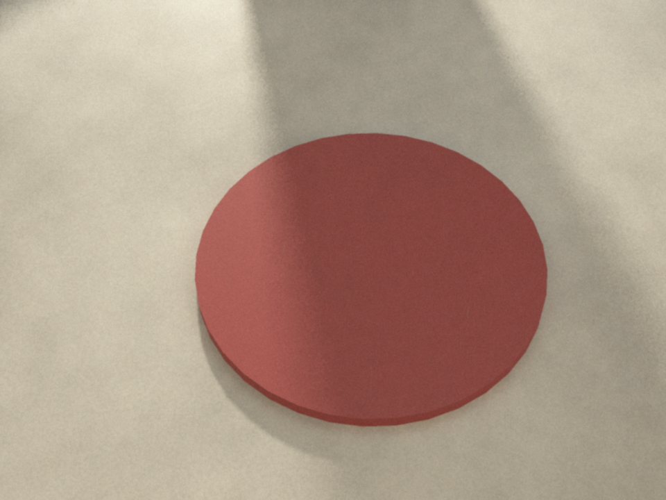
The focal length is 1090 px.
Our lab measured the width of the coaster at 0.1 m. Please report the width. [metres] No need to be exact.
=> 0.1 m
